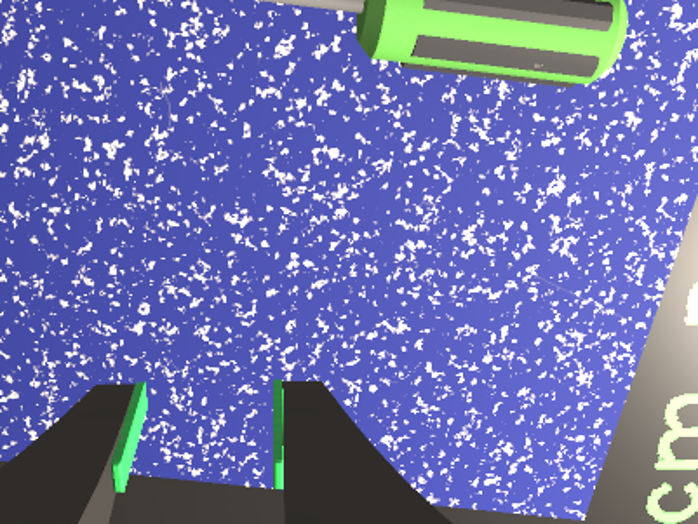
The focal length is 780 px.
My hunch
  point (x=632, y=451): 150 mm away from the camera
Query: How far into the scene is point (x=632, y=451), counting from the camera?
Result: 218 mm
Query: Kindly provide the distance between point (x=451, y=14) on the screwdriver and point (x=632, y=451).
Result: 133 mm
